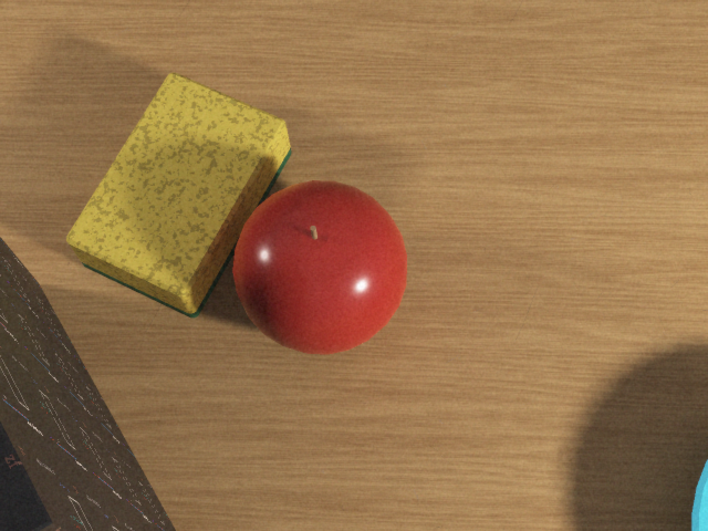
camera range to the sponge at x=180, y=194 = 59.4 centimetres.
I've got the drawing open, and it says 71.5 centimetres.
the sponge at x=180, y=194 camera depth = 71.5 centimetres.
